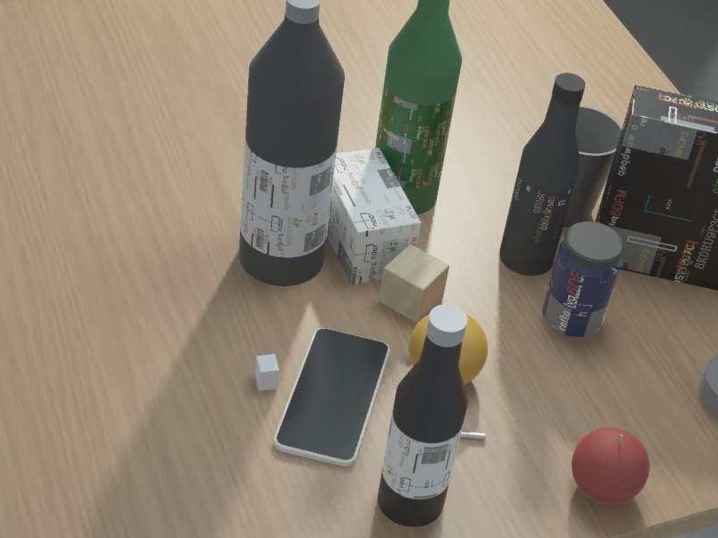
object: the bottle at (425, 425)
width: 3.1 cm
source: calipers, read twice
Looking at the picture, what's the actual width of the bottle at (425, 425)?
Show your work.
Physical size ≈ 3.1 cm (your figure)
Answer: 3.1 cm
